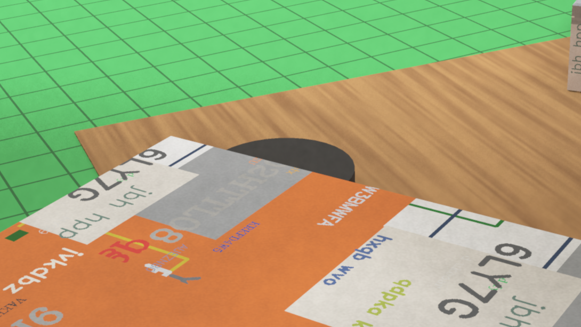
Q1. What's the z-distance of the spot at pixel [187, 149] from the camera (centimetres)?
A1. Roughly 34.3 centimeters.

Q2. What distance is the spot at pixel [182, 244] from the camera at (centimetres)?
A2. Roughly 29.1 centimeters.

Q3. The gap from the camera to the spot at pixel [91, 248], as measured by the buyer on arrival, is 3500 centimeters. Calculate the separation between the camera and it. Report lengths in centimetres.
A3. Roughly 29.1 centimeters. The 3500 centimeters figure must have the wrong number or unit.

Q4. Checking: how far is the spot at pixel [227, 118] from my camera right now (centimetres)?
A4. Roughly 45 centimeters.

